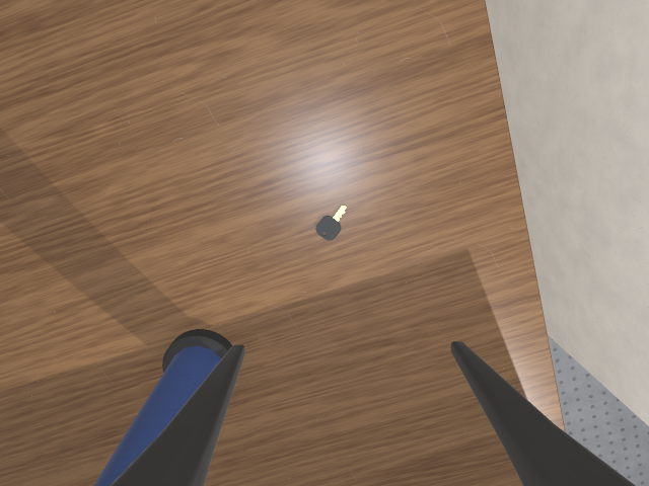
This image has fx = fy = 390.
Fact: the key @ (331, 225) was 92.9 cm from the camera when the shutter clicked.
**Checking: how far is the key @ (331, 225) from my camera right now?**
92.9 cm

